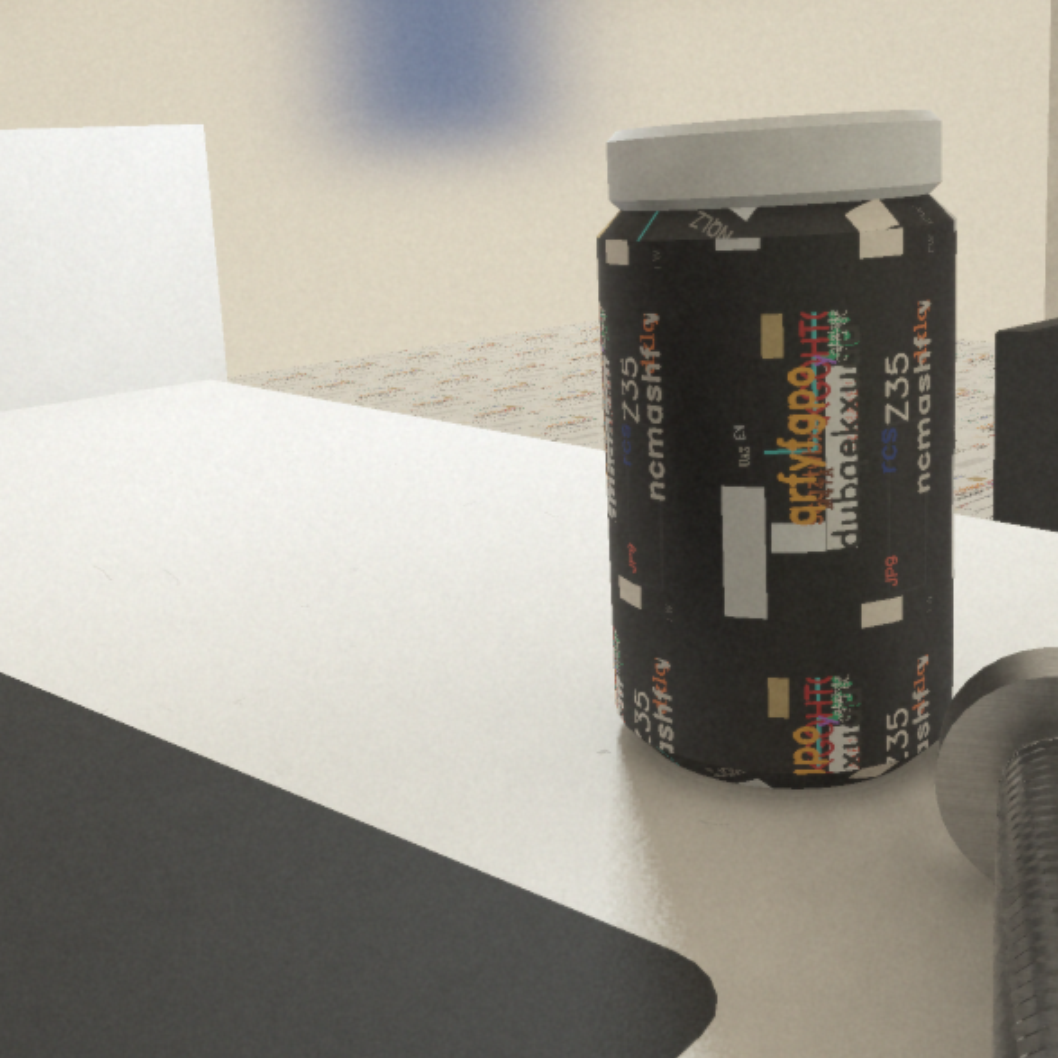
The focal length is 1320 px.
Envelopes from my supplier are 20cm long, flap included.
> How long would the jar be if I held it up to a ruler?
12.1cm
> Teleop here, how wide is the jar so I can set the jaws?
6.4cm
